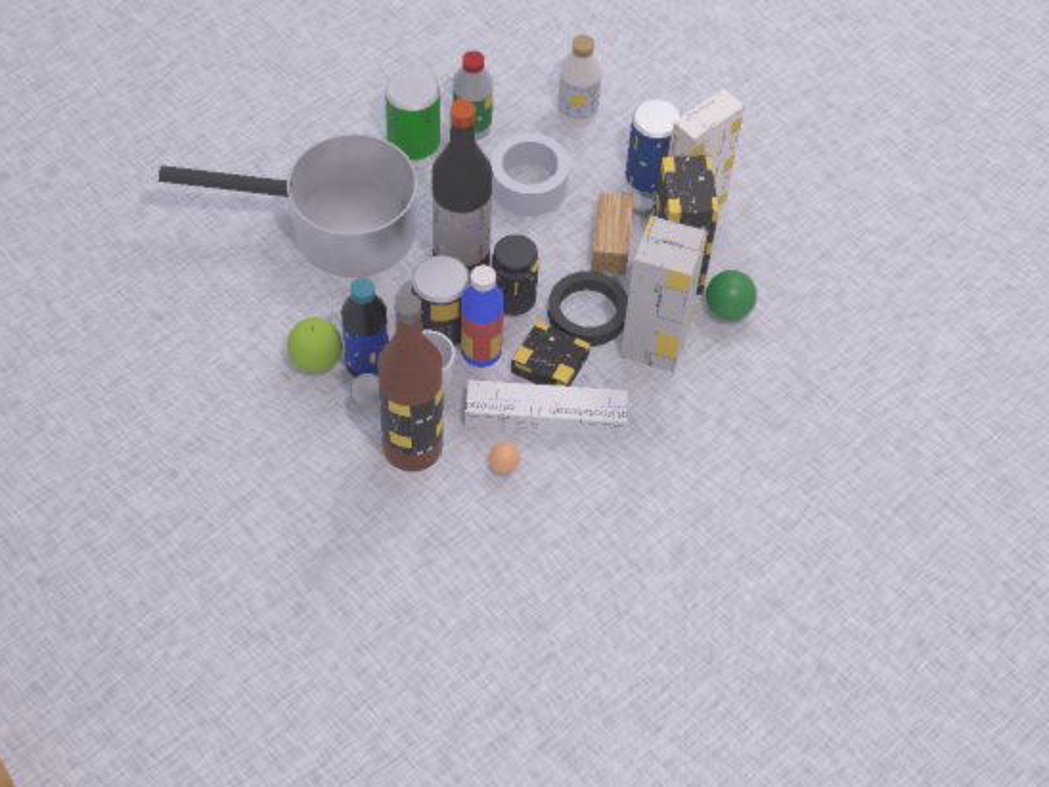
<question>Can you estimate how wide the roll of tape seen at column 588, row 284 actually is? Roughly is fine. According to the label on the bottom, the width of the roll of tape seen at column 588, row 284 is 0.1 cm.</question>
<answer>That 0.1 cm doesn't fit this picture. I'd estimate 0.1 m.</answer>
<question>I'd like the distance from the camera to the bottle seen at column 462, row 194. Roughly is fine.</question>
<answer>approximately 2.3 m</answer>
